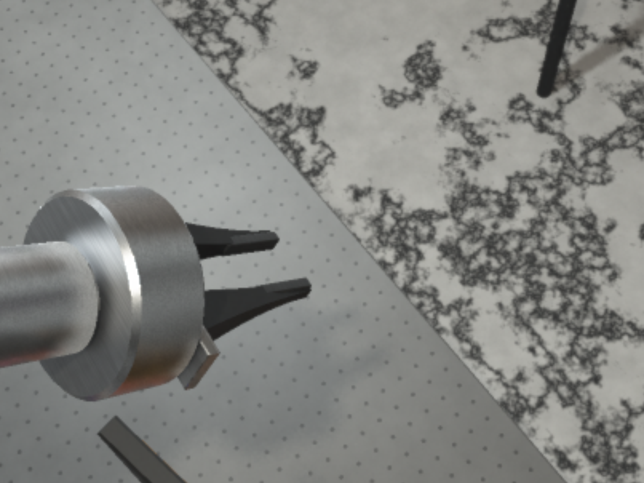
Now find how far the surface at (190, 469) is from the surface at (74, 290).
446 mm

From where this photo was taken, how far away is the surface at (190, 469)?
784 mm

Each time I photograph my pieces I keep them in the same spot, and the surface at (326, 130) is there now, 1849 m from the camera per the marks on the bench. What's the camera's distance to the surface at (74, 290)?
366 mm

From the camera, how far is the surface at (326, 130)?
That 1849 m doesn't fit this picture. I'd estimate 1849 mm.

